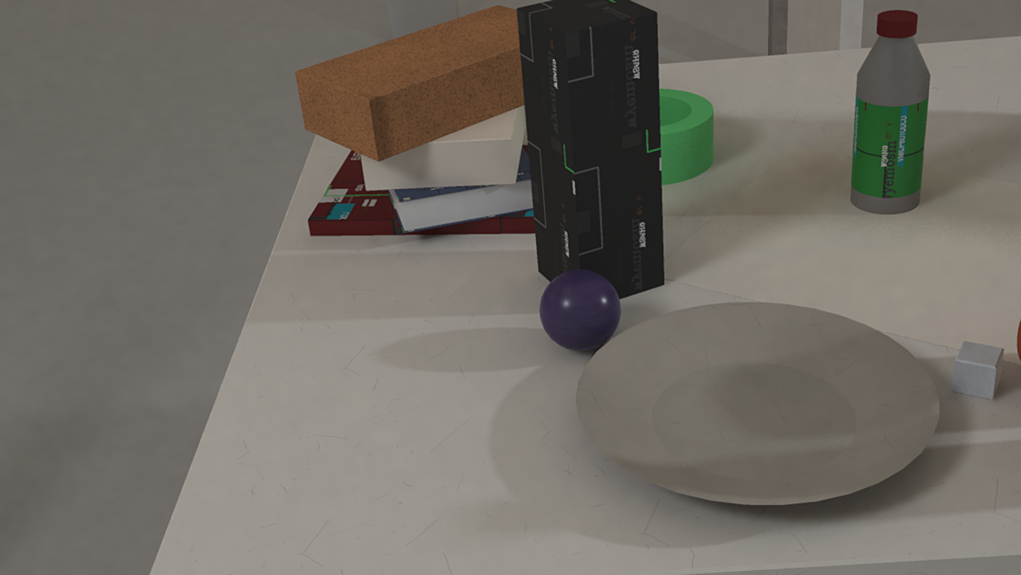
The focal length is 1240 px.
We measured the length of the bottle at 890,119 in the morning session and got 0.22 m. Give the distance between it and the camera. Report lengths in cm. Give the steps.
True size ≈ 22.0 cm (from the question)
Edge pixels: (884, 214), (897, 10)
Size in the image = √((897 − 884)² + (214 − 10)²) = 204 px
Depth = focal length × true size / size in the image = 1240 × 22.0 / 204 = 133.7 cm
